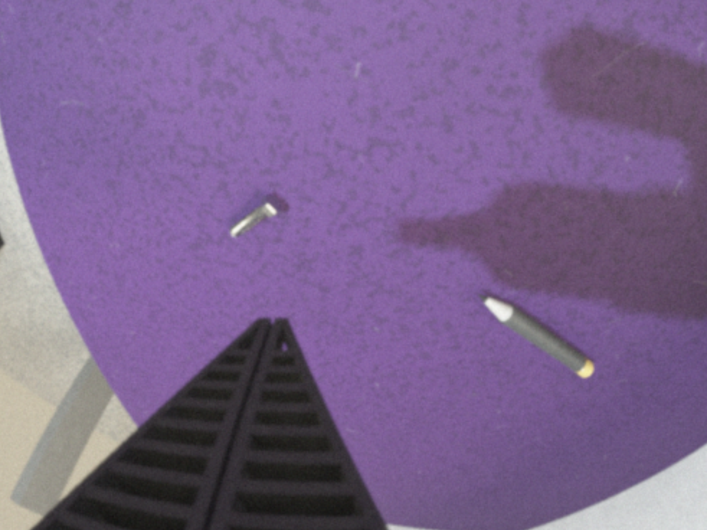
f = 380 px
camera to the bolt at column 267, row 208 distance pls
Approx. 6.2 in.
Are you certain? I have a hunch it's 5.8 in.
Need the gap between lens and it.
Approx. 6.2 in.
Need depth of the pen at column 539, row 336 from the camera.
Approx. 7 in.
